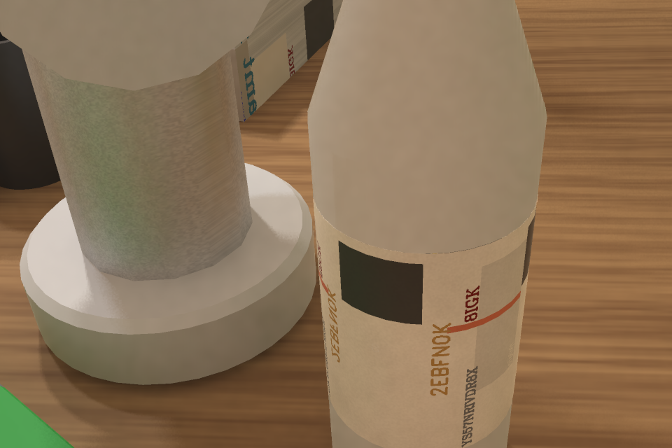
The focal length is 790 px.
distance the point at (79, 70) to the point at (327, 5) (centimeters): 36.1
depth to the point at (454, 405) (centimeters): 22.2
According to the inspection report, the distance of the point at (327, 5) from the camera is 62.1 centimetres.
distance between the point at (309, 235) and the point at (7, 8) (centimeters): 17
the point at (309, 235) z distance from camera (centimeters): 36.6
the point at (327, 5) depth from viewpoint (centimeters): 62.1
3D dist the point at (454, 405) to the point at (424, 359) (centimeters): 2.3
